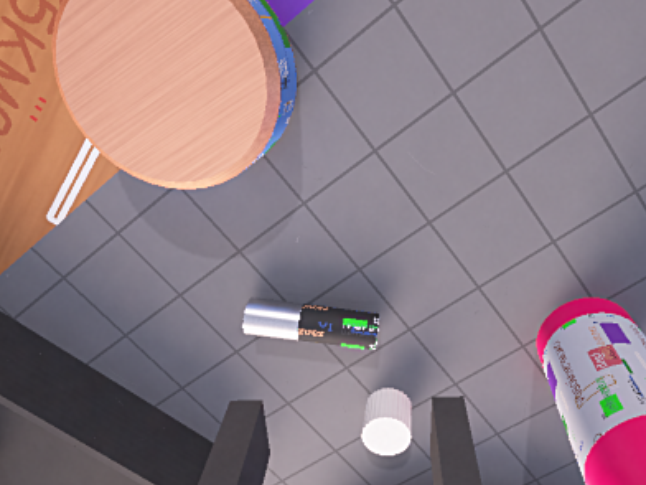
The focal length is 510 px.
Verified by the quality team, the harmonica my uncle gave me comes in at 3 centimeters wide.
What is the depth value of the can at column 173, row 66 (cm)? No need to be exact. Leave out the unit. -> 19
